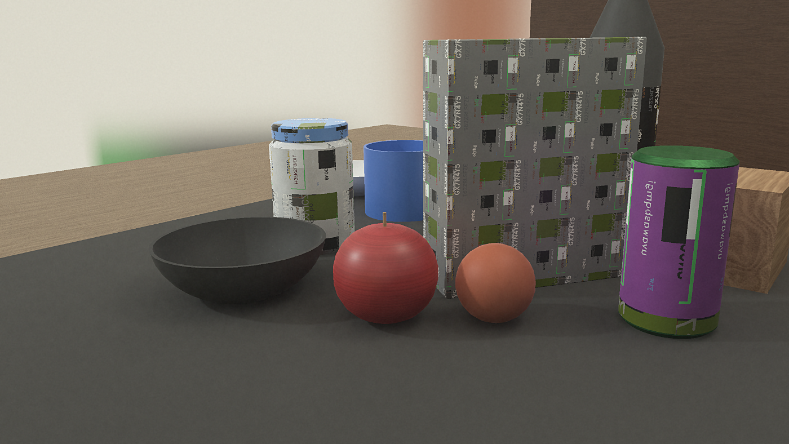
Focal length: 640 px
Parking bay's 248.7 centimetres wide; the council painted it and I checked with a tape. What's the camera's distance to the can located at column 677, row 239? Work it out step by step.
Actual size ≈ 12.9 cm
Edges: (669, 337), (686, 146)
Size in pixels = √((686 - 669)² + (337 - 146)²) = 192 px
Depth = focal length × actual size / size in pixels = 640 × 12.9 / 192 = 43.0 cm
